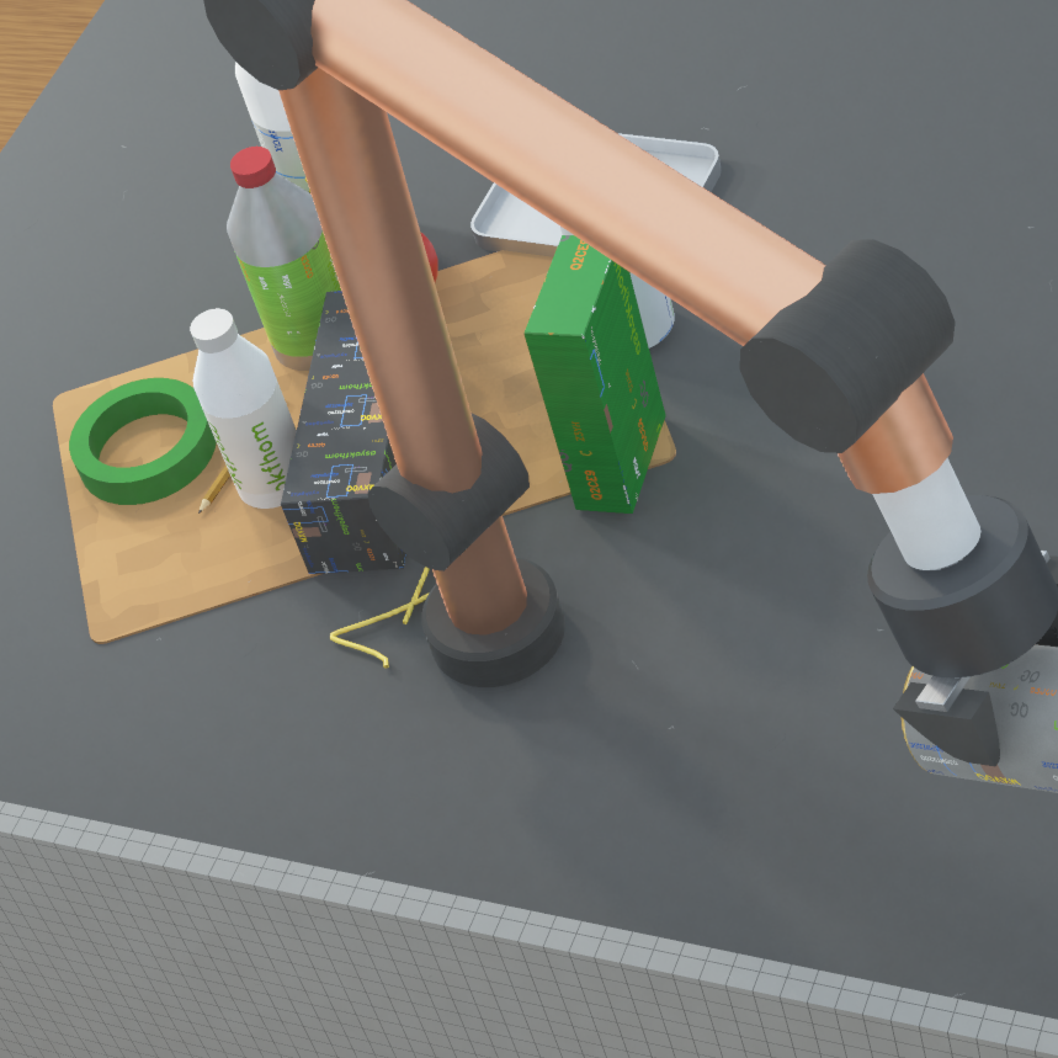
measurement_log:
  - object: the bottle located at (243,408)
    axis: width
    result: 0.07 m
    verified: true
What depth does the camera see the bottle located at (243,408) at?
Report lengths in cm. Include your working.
Real span = 7.0 cm (given)
Opposite edges: (209, 422), (281, 393)
Span in the image = √((281 − 209)² + (422 − 393)²) = 78 px
Focal length ≈ 2840 px
Distance = focal length × real span / span in the image = 2840 × 7.0 / 78 = 254.9 cm
